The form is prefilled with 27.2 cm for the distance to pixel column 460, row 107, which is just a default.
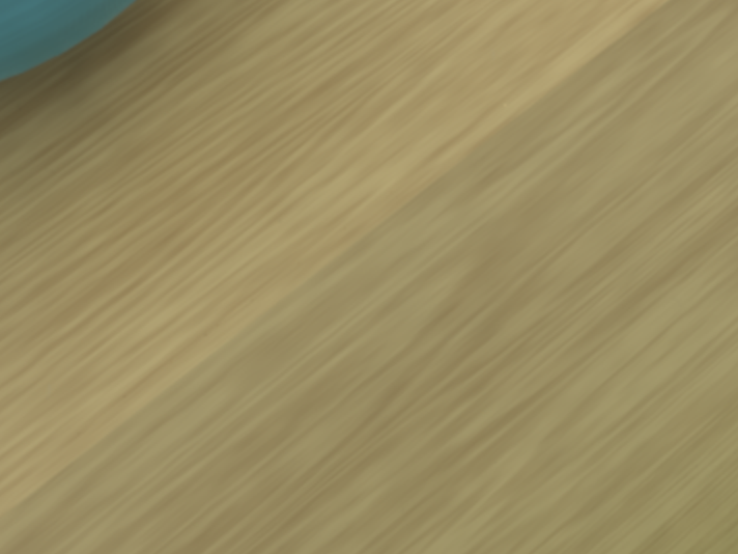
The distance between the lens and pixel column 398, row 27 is 30.1 cm.
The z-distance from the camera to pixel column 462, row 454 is 33.6 cm.
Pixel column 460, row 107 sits 28.5 cm from the camera.
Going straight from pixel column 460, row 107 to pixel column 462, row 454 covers 8.6 cm.
